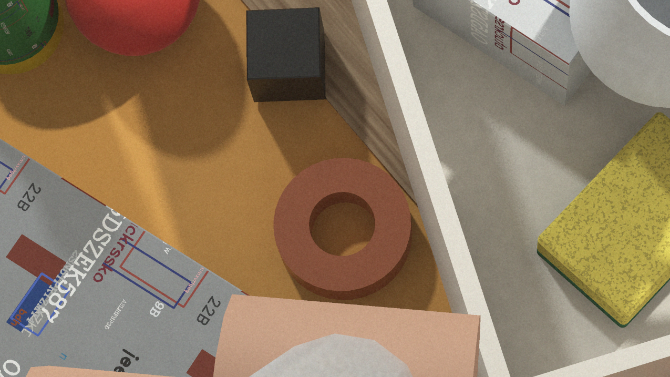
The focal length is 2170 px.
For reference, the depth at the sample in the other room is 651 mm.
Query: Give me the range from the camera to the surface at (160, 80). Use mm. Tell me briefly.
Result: Somewhere near 1092 mm.
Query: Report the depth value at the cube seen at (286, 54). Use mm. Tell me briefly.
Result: 1051 mm or so.
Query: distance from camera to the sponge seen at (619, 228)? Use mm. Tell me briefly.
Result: Somewhere near 1027 mm.
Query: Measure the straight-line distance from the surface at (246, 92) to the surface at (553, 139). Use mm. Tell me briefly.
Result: Roughly 155 mm in a straight line.
